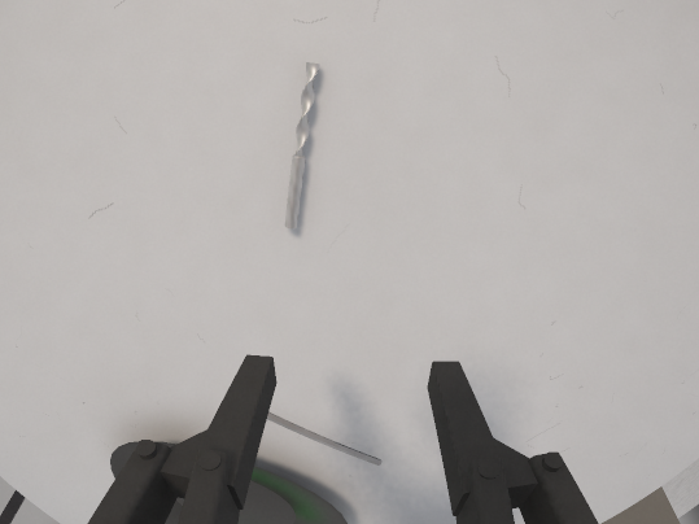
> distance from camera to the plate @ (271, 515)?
Maybe 0.22 metres.
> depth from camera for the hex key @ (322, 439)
That's 0.18 metres.
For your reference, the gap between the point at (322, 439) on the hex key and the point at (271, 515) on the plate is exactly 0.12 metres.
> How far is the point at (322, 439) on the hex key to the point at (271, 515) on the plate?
You said it's 0.12 metres.
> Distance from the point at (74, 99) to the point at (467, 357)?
Straight line: 0.21 metres.
